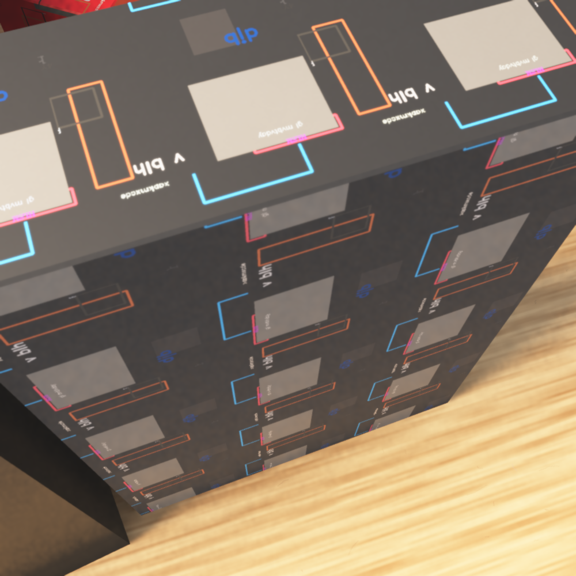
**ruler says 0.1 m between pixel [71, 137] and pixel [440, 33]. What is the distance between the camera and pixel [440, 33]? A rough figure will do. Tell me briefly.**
0.19 m from the camera.

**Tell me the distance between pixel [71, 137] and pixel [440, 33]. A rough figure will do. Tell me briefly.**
Based on your figure, 0.1 m.

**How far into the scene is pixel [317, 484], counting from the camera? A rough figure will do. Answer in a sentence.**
It's 0.4 m away.

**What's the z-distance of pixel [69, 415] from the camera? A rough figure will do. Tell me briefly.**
Depth: 0.23 m.

